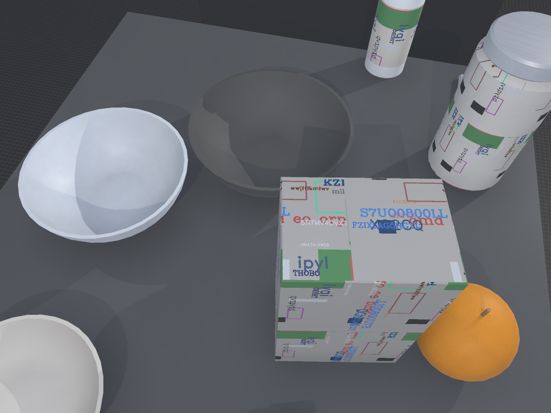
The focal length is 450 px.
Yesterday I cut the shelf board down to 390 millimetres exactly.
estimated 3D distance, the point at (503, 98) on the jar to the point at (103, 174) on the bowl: 354 millimetres.
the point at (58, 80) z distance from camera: 1668 millimetres.
